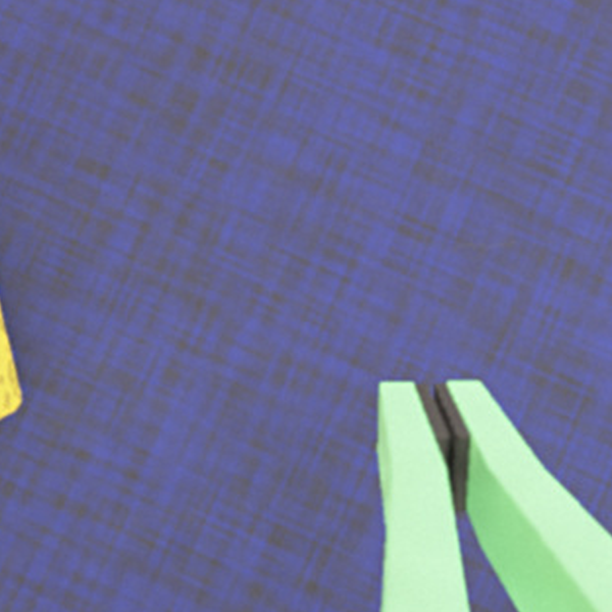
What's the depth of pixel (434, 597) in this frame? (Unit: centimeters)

approximately 8.6 cm

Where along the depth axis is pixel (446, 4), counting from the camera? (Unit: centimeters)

approximately 16.6 cm

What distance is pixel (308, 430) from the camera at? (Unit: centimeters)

approximately 16.9 cm

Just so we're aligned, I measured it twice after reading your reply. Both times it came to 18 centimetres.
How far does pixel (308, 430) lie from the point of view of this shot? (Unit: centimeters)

18 cm

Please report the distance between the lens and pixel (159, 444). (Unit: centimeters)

approximately 17.8 cm

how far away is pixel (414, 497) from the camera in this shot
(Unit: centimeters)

approximately 10.9 cm

